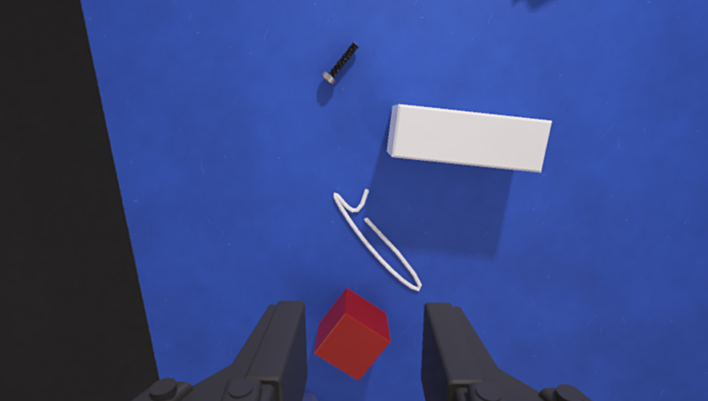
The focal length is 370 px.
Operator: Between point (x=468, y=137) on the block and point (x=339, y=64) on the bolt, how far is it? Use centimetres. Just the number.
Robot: 10.6
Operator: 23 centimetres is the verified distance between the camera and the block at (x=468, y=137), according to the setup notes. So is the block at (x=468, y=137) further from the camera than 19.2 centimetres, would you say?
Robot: Yes
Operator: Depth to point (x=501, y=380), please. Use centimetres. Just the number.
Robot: 7.3
